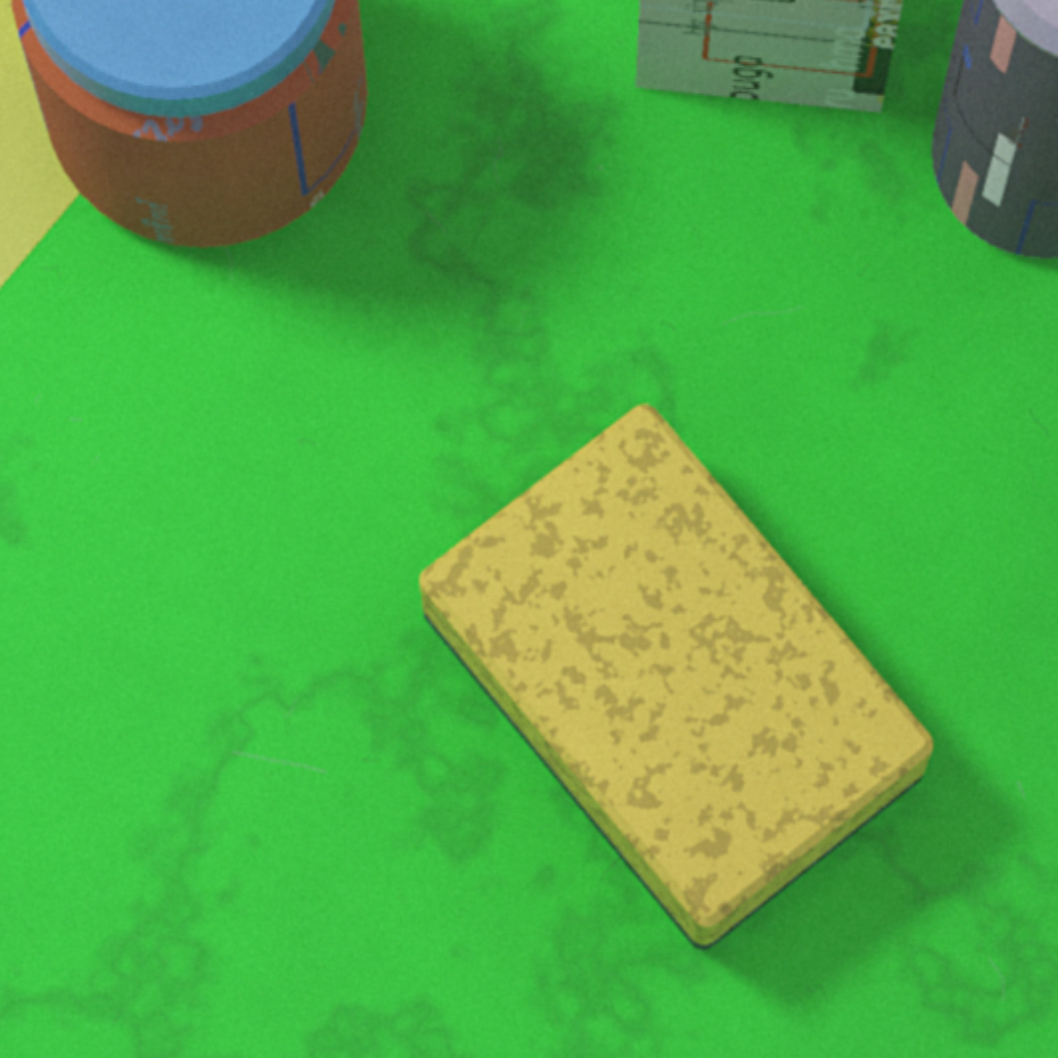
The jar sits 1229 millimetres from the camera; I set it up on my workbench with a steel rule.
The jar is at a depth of 1229 millimetres.
